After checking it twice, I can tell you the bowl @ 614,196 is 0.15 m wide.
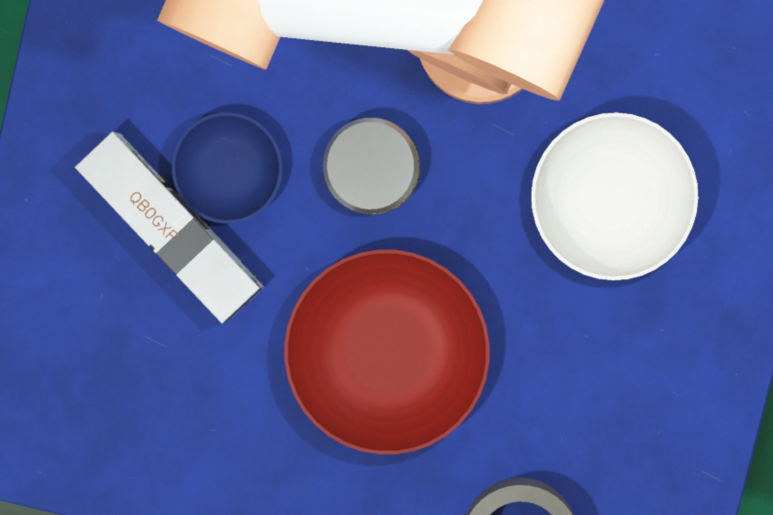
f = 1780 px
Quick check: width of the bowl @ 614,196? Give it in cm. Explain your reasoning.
Physical span = 15.0 cm (given)
Answer: 15.0 cm
